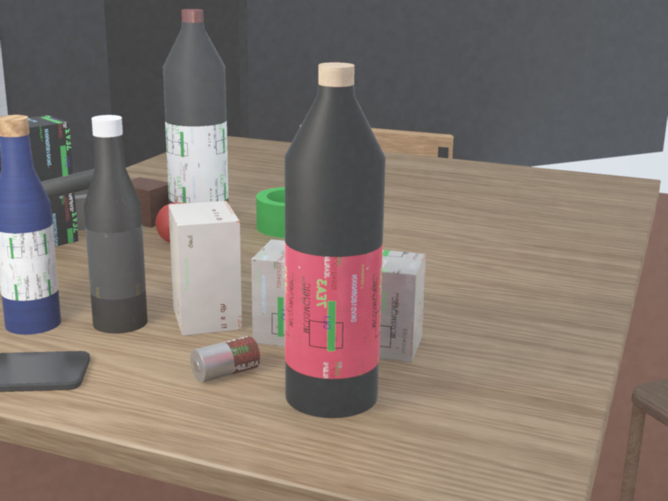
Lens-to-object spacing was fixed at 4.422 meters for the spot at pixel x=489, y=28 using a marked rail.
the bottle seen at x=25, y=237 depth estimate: 0.815 meters.
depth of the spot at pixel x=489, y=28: 4.422 meters.
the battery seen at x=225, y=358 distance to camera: 0.755 meters.
